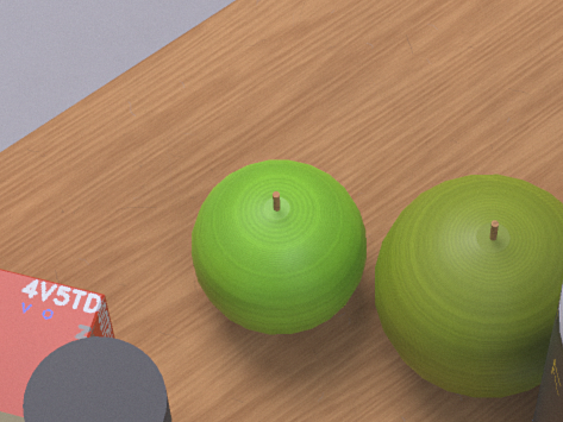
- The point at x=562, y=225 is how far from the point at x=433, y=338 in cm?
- About 6 cm
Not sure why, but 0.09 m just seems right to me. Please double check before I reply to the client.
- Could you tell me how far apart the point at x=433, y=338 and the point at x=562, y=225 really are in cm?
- About 6 cm
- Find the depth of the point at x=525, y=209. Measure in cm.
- About 69.8 cm
